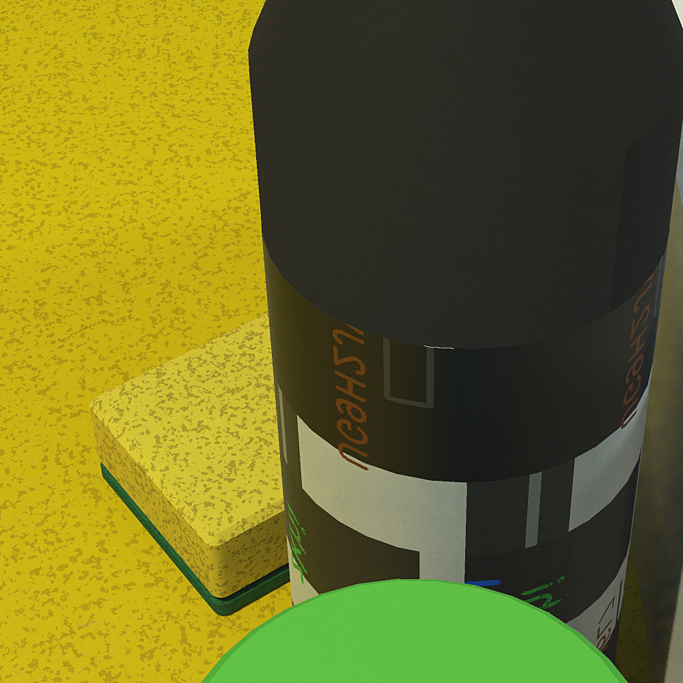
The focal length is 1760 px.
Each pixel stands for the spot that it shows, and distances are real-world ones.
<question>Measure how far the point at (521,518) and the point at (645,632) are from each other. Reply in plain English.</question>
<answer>They're about 4.8 inches apart.</answer>
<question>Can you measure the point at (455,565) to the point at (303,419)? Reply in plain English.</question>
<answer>1.6 inches or so.</answer>
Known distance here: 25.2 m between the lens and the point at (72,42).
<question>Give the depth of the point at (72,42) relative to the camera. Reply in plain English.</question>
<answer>That 25.2 m doesn't fit this picture. I'd estimate 25.2 inches.</answer>
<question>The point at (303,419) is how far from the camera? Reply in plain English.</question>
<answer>About 13.2 inches.</answer>
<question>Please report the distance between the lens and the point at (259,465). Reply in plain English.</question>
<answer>Close to 17.5 inches.</answer>
